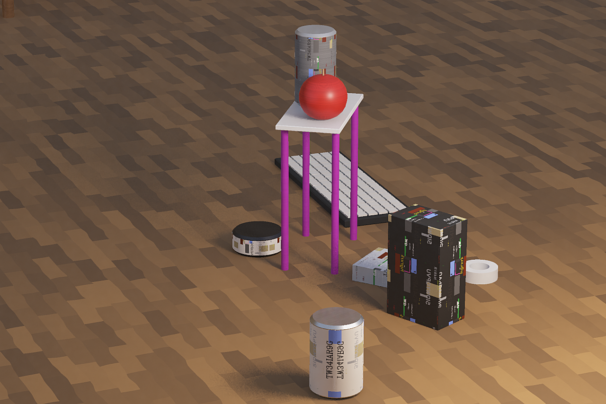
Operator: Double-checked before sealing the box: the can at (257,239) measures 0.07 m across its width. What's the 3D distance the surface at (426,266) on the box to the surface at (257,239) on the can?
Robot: 0.34 m
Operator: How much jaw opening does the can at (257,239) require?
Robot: It's 0.07 m.
